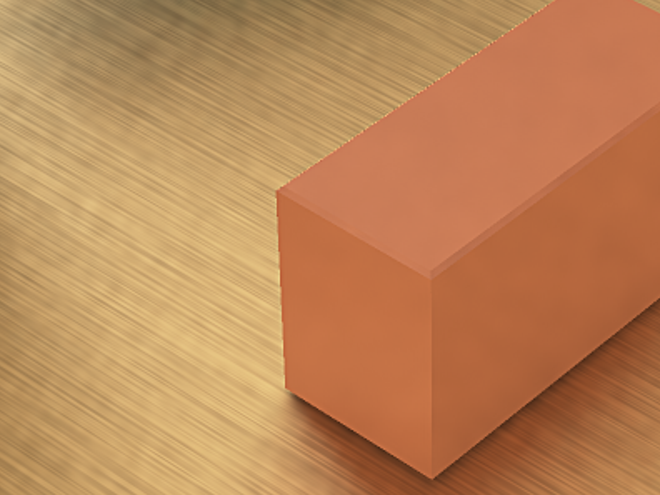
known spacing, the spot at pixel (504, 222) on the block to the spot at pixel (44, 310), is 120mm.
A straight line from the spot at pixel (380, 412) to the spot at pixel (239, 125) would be 117mm long.
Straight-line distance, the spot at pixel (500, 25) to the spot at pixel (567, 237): 135mm.
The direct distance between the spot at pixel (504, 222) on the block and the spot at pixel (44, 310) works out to 120mm.
